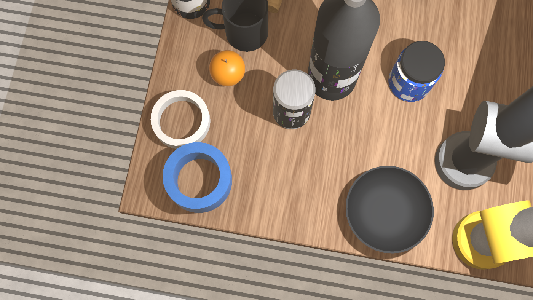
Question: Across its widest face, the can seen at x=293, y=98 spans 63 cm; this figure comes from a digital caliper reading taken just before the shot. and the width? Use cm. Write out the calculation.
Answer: 63 cm can't be right, so I'll go by the picture.
Distance ≈ 94.7 cm
Edge pixels: (273, 99), (313, 99)
Apparent size = 313 − 273 = 40 px
Focal length ≈ 610 px
Real size = distance × apparent size ÷ focal length = 94.7 × 40 ÷ 610 = 6.2 cm
